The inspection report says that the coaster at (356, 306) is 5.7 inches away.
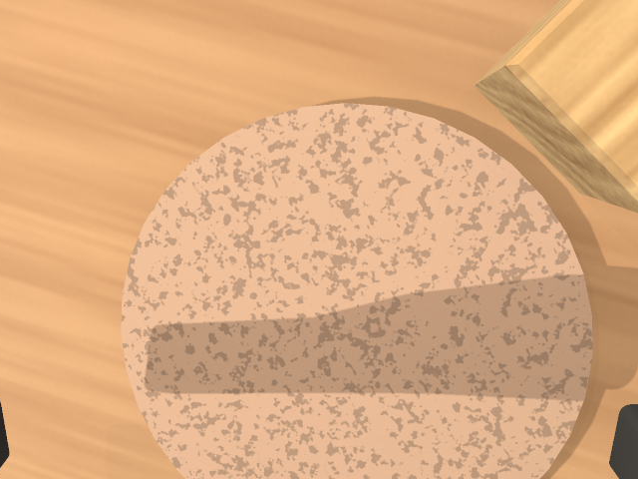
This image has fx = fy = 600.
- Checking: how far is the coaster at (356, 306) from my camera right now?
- The depth is 5.7 inches.
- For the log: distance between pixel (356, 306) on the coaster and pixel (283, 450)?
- Straight line: 1.7 inches.
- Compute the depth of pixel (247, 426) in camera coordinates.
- The depth is 6.1 inches.
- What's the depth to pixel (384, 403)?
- 5.8 inches.
